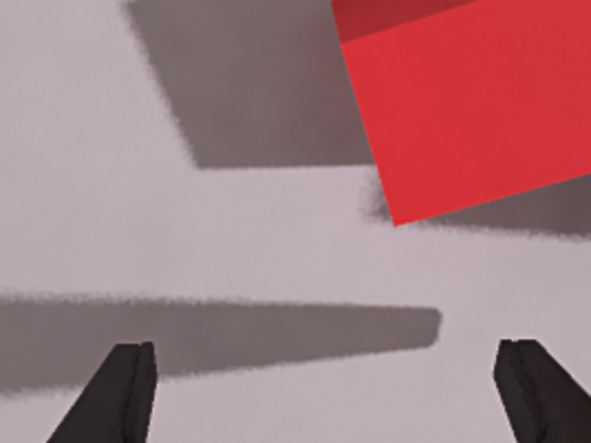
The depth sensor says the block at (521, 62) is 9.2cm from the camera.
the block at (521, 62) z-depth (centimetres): 9.2
